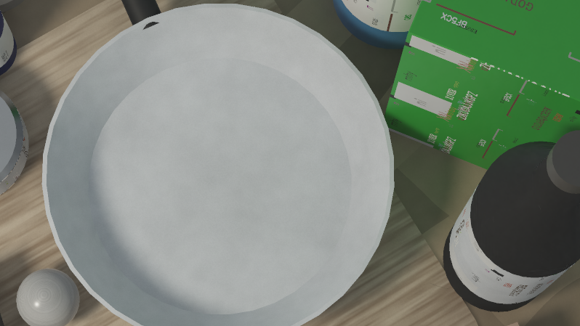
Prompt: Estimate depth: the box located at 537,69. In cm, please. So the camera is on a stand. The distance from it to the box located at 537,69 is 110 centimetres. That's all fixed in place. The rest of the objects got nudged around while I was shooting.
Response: 110 centimetres

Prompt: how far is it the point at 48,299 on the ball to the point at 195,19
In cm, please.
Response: around 26.6 centimetres

